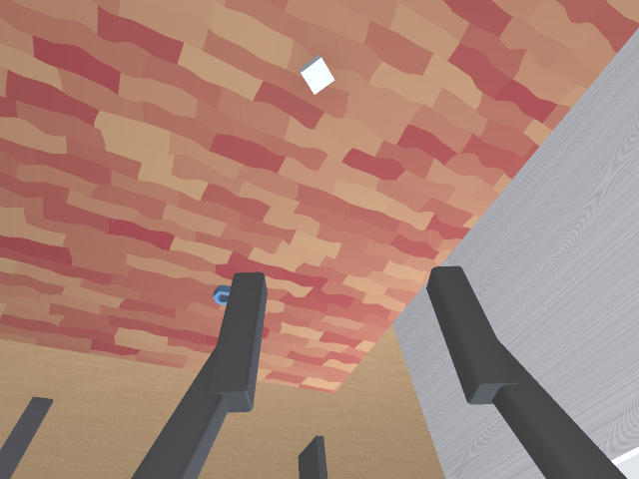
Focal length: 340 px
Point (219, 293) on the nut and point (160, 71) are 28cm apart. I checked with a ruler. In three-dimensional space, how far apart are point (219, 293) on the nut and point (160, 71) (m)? Using the given value, 0.28 m.
